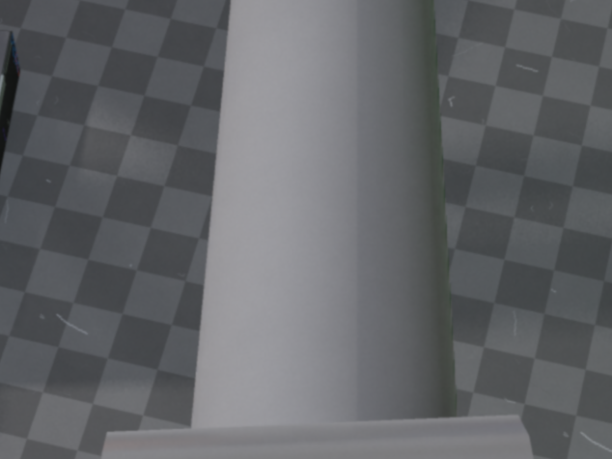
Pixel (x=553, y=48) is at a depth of 35 inches.
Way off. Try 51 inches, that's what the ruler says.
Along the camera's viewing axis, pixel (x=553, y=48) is 51 inches out.
